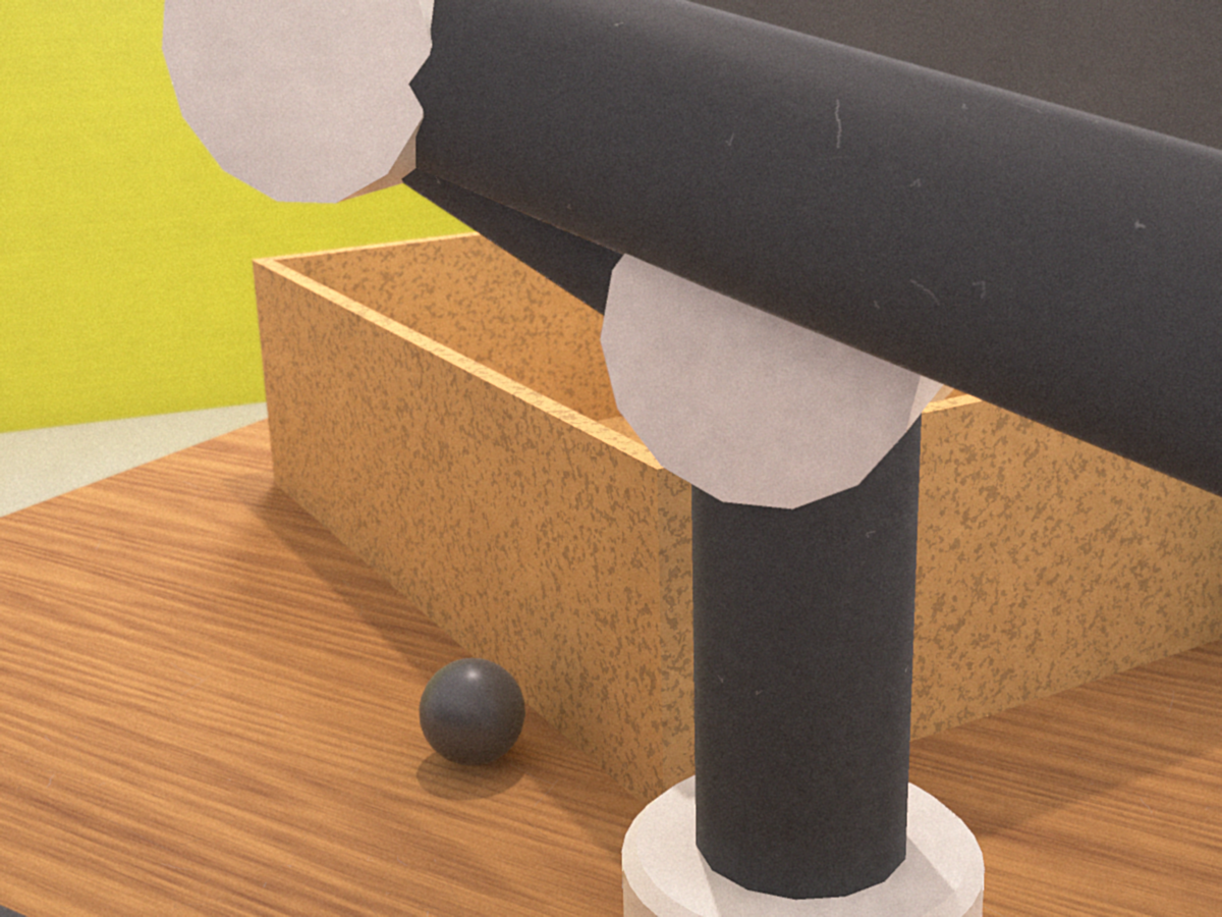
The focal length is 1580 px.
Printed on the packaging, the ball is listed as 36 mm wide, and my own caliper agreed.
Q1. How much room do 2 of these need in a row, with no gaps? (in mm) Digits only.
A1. 72

